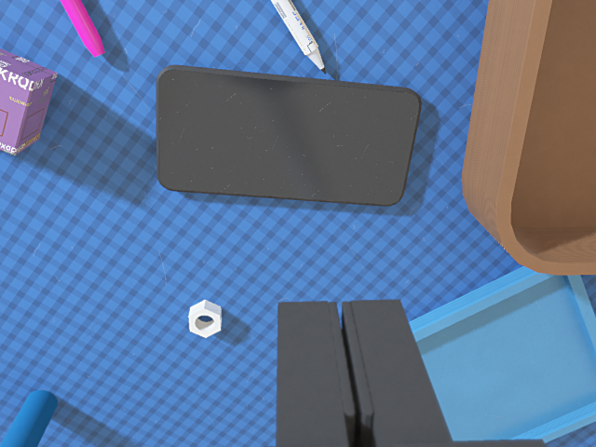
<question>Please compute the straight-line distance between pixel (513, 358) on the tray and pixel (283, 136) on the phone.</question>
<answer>22.9cm</answer>
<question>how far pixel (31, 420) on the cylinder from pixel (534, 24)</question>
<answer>35.8cm</answer>
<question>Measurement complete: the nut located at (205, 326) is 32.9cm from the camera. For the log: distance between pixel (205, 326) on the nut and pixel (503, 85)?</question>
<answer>22.3cm</answer>
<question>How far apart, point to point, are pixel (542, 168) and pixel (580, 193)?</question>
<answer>3.2cm</answer>
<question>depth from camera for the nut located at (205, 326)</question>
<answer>32.9cm</answer>
